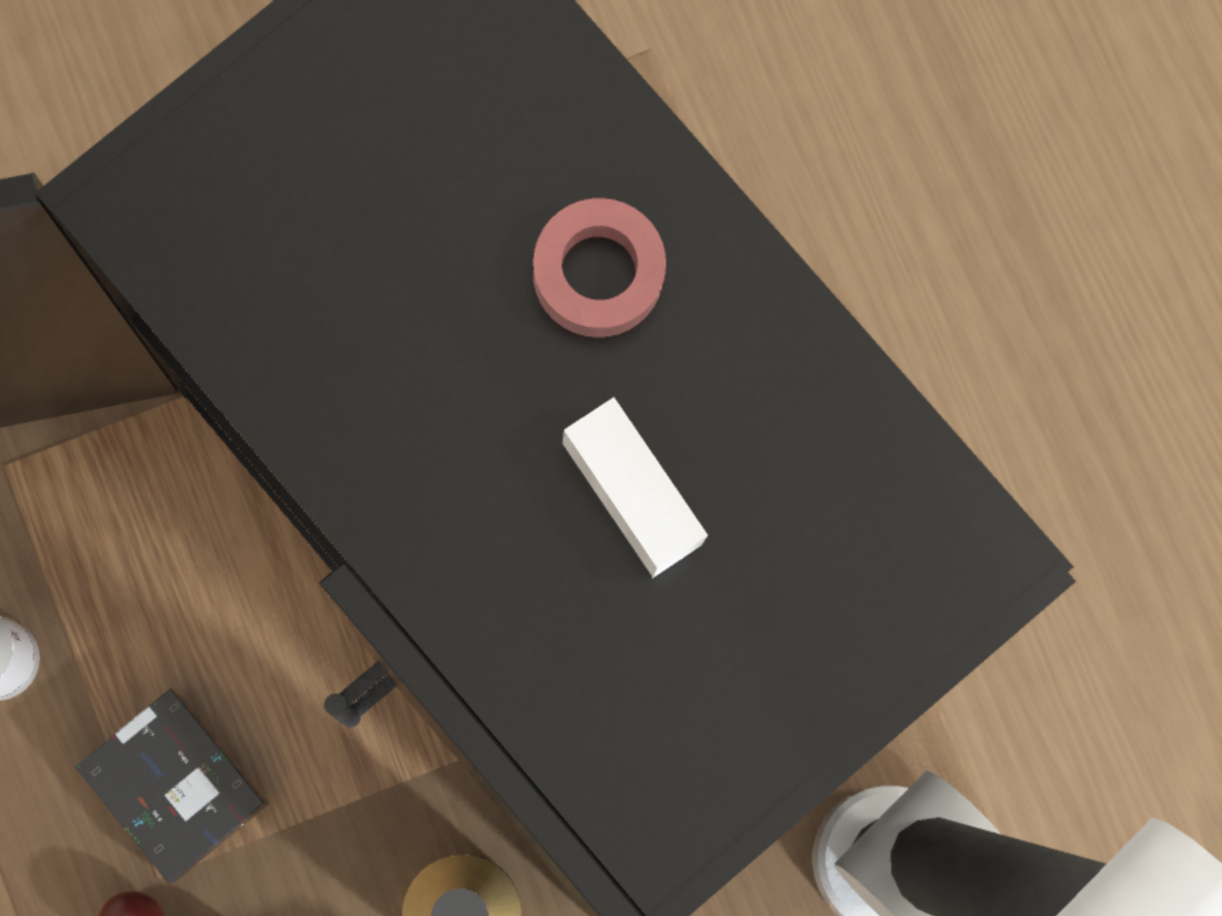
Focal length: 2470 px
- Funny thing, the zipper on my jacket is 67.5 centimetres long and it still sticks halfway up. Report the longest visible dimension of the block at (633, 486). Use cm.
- Approx. 7 centimetres.
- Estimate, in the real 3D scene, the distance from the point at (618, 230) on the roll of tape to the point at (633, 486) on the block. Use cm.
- Approx. 11.2 centimetres.
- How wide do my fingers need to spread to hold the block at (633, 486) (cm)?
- Approx. 2.8 centimetres.
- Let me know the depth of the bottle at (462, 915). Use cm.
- Approx. 128 centimetres.
